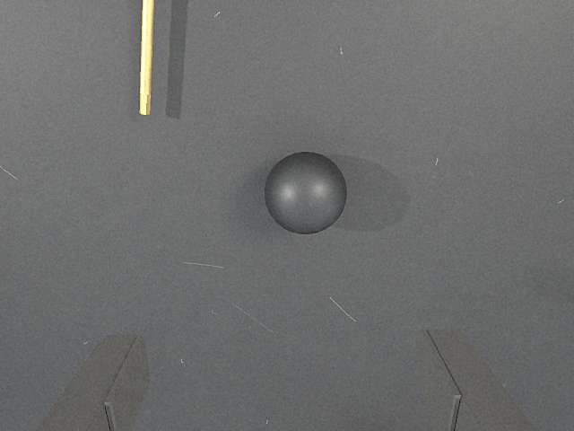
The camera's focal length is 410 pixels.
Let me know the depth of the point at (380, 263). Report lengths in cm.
25.5 centimetres.
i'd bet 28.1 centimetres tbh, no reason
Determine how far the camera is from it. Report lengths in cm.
25.5 centimetres.
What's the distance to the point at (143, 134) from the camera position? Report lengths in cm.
22.1 centimetres.
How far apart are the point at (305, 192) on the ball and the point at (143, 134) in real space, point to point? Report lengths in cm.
9.7 centimetres.
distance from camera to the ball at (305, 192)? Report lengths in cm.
19.2 centimetres.
